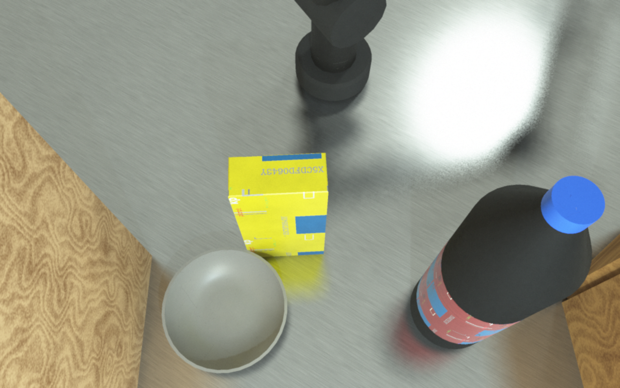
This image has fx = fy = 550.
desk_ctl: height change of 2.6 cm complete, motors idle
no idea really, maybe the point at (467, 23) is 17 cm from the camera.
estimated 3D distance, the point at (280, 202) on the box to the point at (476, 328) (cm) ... 20
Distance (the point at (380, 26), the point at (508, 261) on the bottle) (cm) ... 48
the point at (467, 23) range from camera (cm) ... 75
